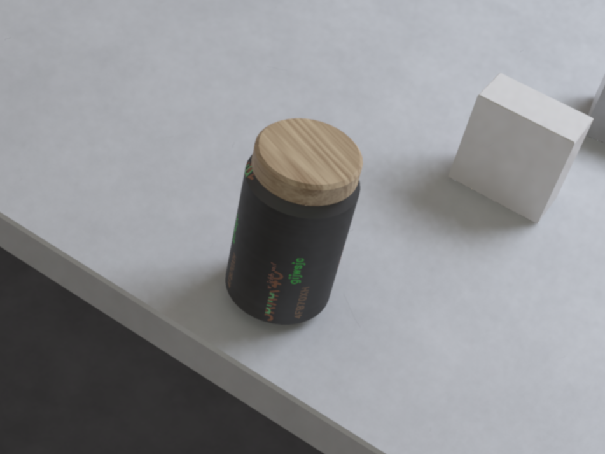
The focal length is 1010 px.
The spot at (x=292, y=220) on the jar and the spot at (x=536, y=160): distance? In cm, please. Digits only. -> 22.3
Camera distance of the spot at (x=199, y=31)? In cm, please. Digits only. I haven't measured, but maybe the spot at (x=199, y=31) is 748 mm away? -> 81
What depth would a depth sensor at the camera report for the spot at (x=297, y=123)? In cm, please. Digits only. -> 56
